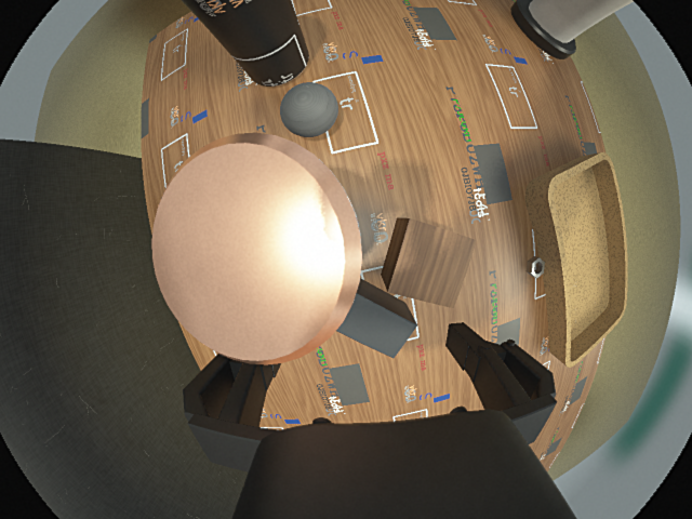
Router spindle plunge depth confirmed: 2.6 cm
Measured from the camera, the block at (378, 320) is 14 cm away.
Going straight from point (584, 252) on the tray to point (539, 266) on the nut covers 7.5 cm.
